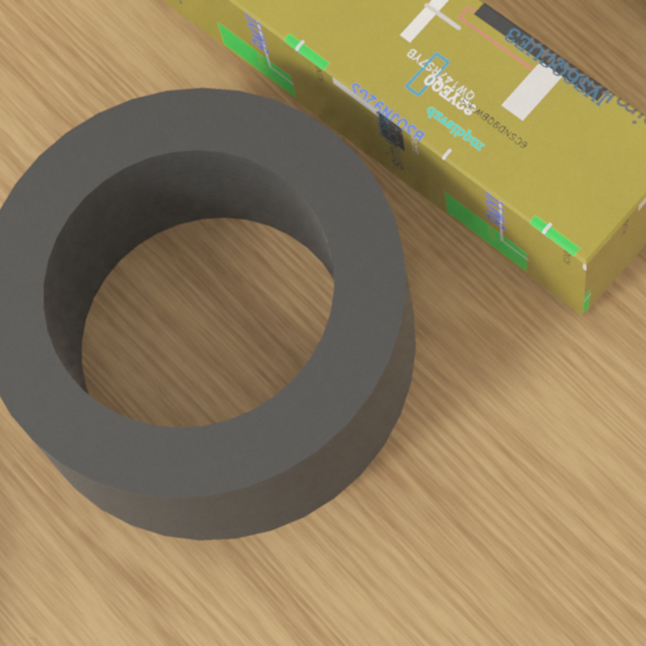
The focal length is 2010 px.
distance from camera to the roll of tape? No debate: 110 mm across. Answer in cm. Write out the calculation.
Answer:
Real size ≈ 11.0 cm (your figure)
Endpoints: (42, 451), (368, 170)
Apparent size = √((368 − 42)² + (451 − 170)²) = 430 px
Depth = focal length × real size / apparent size = 2010 × 11.0 / 430 = 51.4 cm
